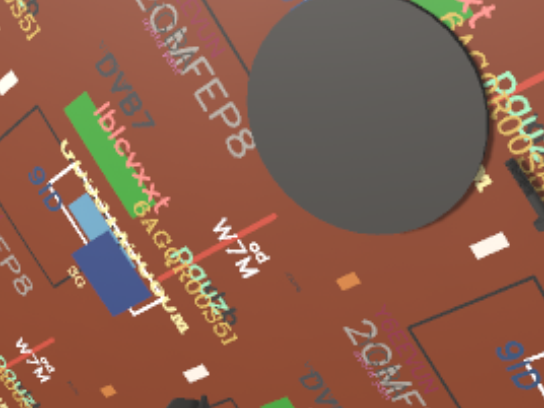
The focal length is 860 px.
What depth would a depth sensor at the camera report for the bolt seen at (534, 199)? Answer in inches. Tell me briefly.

Roughly 10.7 inches.

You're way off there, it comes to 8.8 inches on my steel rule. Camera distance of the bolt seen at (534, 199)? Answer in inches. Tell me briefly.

From what you told me, 8.8 inches.

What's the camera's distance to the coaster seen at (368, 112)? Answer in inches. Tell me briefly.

9.4 inches from the camera.

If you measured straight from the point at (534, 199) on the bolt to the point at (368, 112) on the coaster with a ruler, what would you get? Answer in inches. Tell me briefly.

Straight line: 2.1 inches.

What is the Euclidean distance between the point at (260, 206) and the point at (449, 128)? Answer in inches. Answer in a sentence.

It comes to 2.7 inches.

